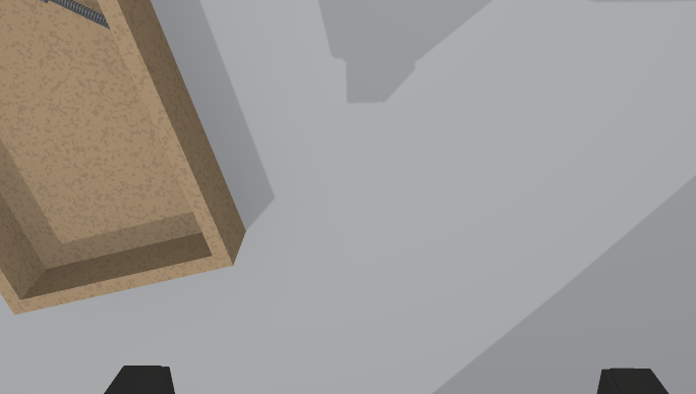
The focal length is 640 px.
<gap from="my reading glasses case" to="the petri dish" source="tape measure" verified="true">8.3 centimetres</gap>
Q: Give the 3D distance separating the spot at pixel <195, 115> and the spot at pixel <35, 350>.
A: Around 11.6 centimetres.
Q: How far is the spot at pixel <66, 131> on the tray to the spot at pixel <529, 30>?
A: Around 13.7 centimetres.
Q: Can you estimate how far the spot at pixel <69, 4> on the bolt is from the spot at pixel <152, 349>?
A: Around 12.3 centimetres.
